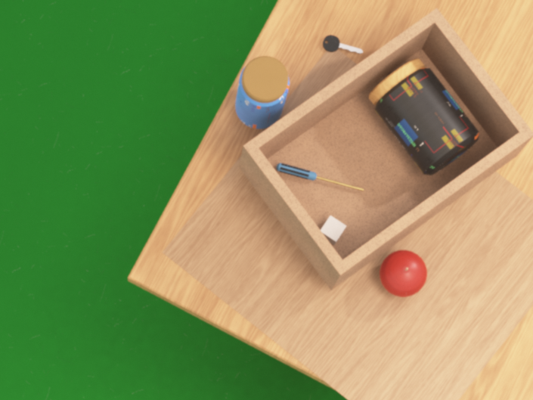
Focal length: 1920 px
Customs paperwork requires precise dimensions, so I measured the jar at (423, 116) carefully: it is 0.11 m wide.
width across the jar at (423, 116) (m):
0.11
